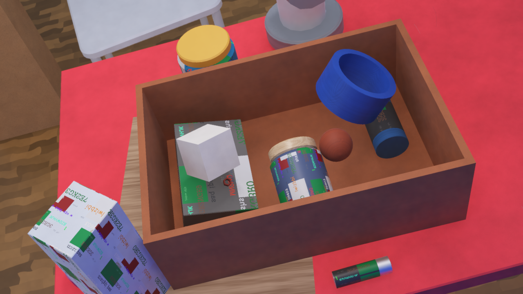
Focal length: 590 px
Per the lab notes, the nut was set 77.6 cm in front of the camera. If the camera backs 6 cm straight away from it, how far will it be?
83.6 cm

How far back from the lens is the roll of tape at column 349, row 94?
~74.4 cm

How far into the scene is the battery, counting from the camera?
~70.4 cm

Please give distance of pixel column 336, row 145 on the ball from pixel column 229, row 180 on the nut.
~14.9 cm

